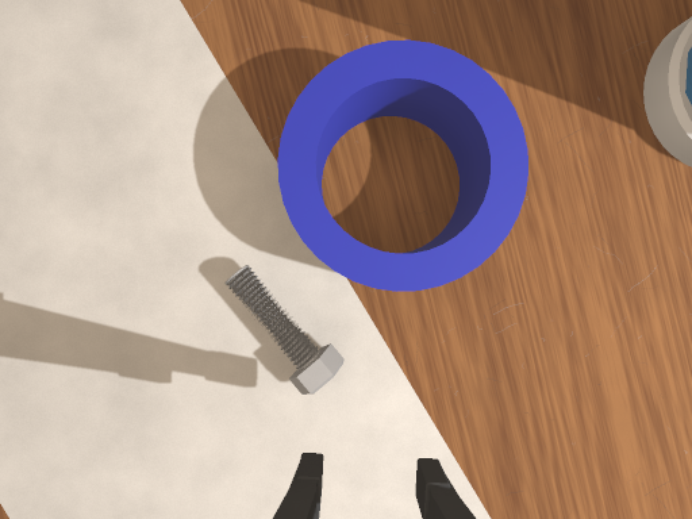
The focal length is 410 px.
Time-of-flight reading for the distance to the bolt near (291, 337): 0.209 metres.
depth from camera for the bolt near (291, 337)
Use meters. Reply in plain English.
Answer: The answer is 0.209 metres.
